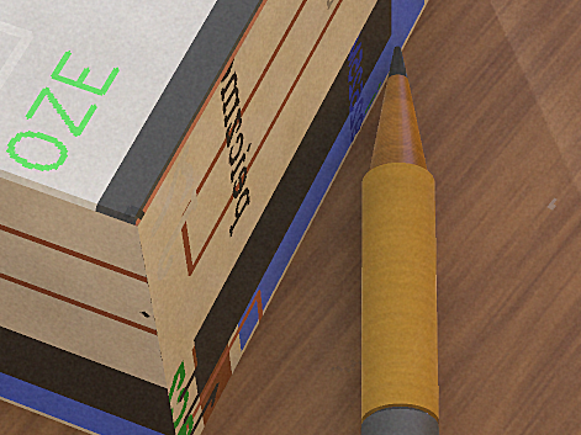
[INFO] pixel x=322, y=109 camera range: 393 mm.
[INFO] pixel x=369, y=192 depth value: 403 mm.
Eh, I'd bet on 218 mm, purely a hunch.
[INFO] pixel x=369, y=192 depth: 403 mm.
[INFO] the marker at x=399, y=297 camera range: 388 mm.
